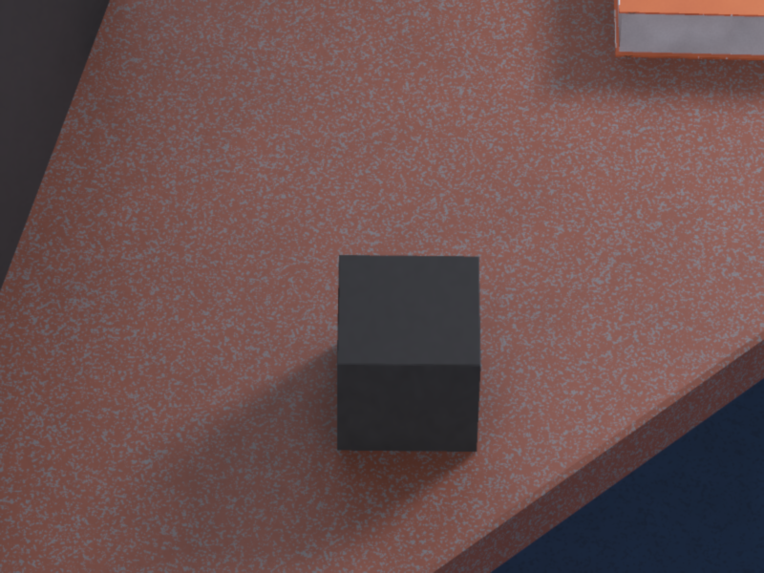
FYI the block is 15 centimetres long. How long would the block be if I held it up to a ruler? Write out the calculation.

True size = 15.0 cm (from the question)
No estimate is needed, so the answer is 15.0 cm.
